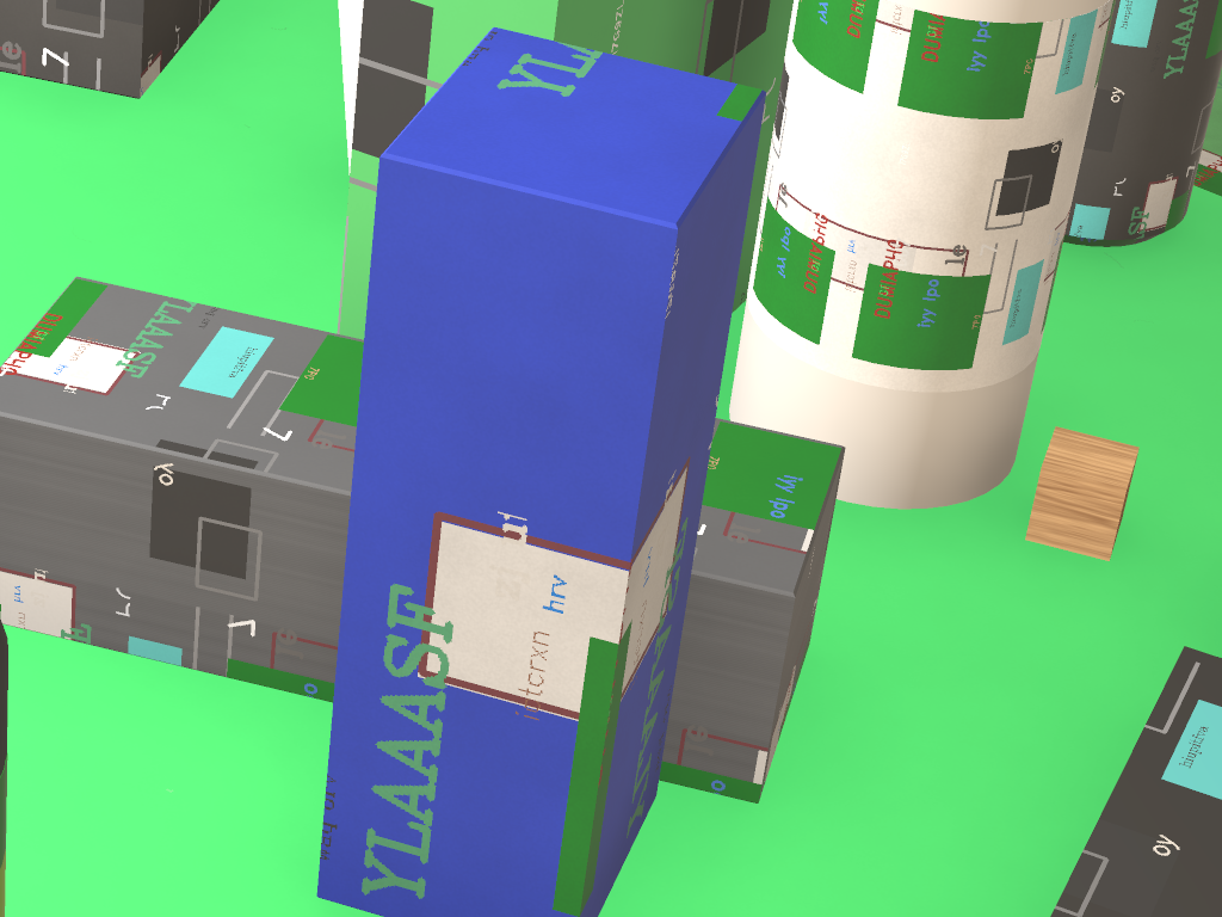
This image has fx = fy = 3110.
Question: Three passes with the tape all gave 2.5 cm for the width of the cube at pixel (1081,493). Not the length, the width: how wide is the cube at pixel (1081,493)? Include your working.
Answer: Real span ≈ 2.5 cm, as given
Answer: 2.5 cm
